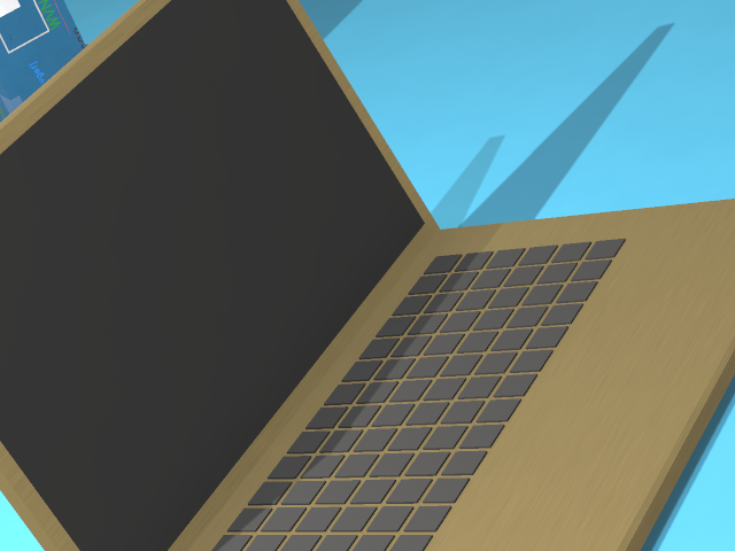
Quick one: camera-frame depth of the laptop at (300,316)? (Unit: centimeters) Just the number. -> 99.9
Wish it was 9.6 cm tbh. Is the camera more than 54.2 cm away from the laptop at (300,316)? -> Yes
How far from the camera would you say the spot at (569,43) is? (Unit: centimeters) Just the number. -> 129.1
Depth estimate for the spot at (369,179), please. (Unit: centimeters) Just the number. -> 106.3
